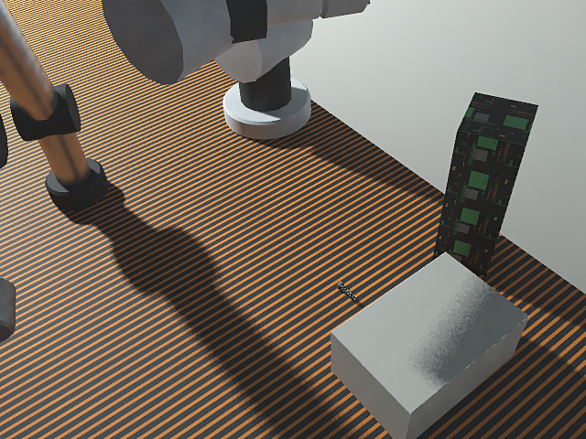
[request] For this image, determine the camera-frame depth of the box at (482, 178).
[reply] ~60 centimetres
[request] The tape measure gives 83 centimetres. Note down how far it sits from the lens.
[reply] 83 centimetres
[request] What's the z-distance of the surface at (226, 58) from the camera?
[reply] ~116 centimetres
